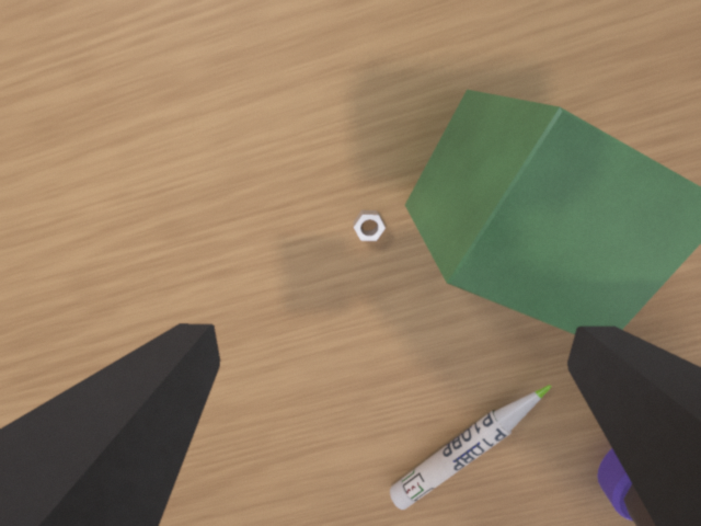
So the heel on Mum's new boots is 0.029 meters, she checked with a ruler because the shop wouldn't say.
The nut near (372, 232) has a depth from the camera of 0.19 meters.
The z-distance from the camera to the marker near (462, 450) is 0.249 meters.
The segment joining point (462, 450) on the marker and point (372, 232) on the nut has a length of 0.158 meters.
